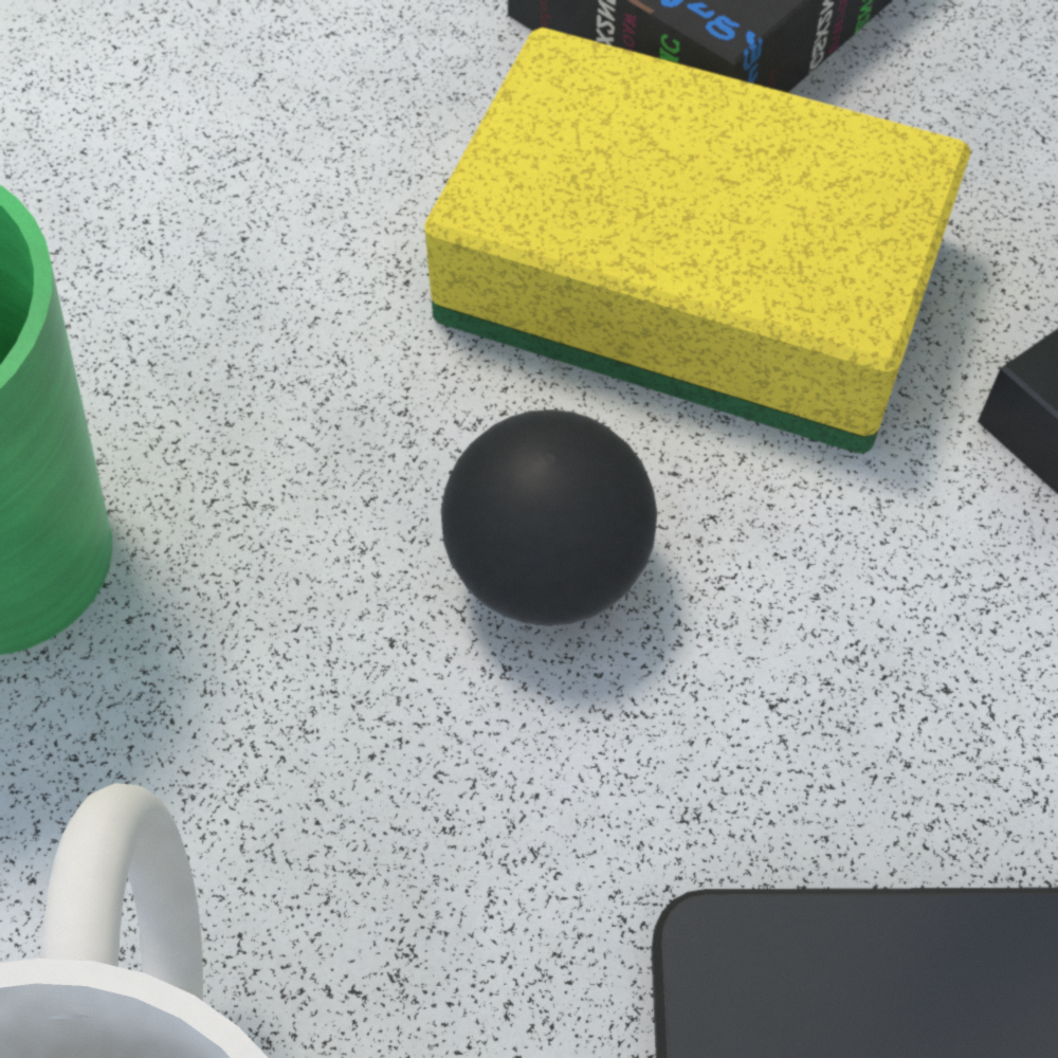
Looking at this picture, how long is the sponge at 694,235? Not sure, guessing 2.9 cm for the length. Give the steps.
Distance from the camera ≈ 33.3 cm
Opposite edges: (460, 157), (920, 300)
Size in the image = sqrt((920 - 460)^2 + (300 - 157)^2) = 482 px
Focal length ≈ 1560 px
Real size = distance from the camera * size in the image / focal length = 33.3 * 482 / 1560 = 10.3 cm
